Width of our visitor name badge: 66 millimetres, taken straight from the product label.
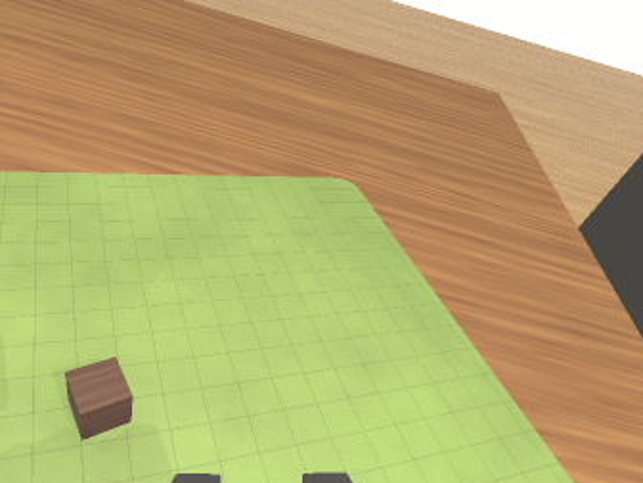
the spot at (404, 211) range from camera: 346 millimetres
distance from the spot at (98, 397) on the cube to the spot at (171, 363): 42 millimetres
